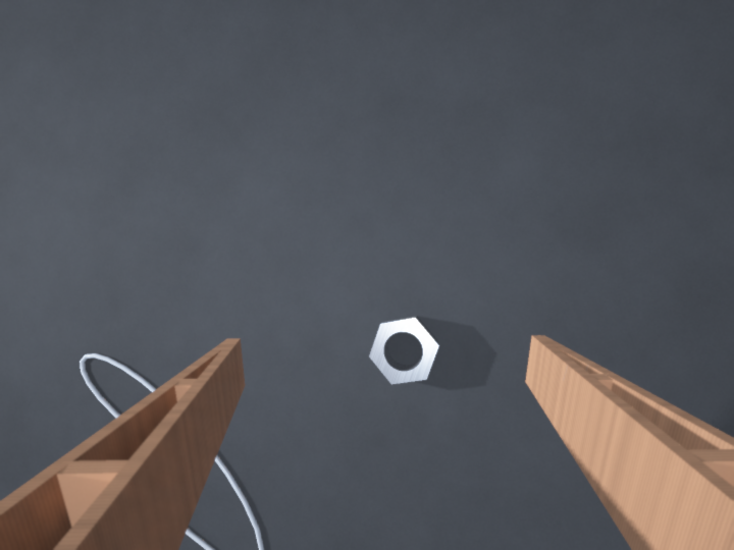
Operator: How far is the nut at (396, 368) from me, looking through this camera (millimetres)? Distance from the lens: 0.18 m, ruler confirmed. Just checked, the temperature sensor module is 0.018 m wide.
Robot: 180 mm
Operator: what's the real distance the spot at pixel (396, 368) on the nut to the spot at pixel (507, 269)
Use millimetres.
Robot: 69 mm
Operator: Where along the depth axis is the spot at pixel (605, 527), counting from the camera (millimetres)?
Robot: 173 mm
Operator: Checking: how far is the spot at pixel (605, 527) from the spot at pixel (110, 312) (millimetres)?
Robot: 270 mm
